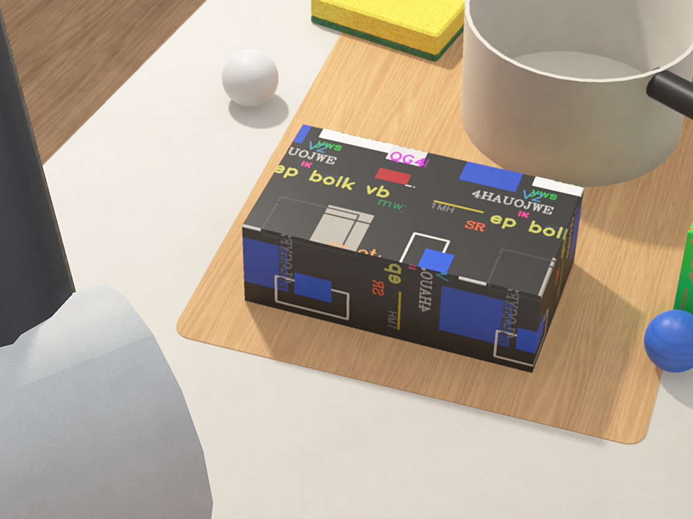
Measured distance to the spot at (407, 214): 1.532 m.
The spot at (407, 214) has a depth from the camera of 1.532 m.
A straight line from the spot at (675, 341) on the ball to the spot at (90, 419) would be 0.832 m long.
